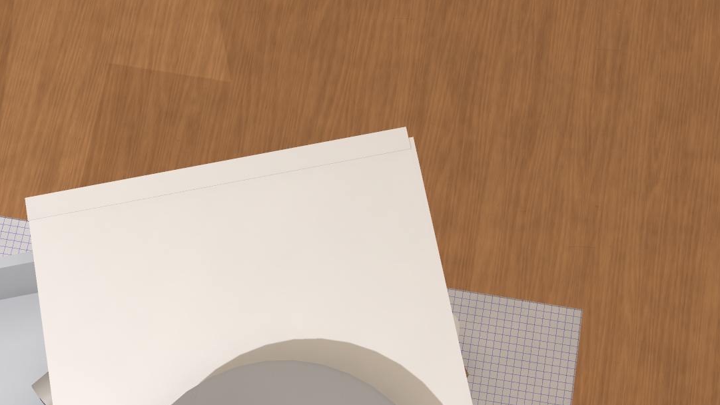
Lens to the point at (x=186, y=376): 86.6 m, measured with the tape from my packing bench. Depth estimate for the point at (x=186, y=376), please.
About 86.6 centimeters, going by the photo. Is 86.6 m a typo?

